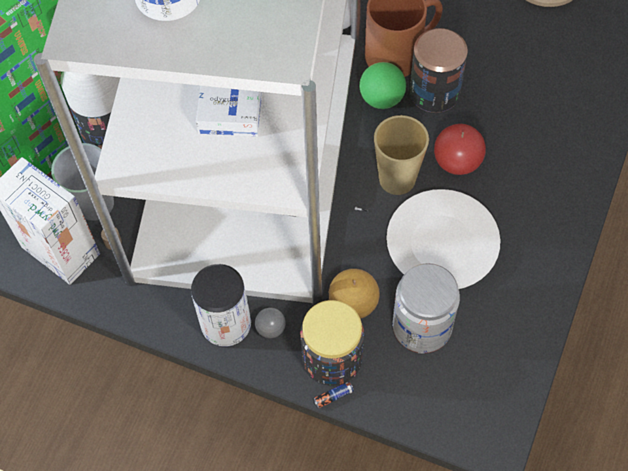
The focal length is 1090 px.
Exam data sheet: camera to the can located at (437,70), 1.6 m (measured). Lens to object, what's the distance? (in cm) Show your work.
Depth = 160.0 cm (given)
There's nothing to calculate: the depth is 160.0 cm.
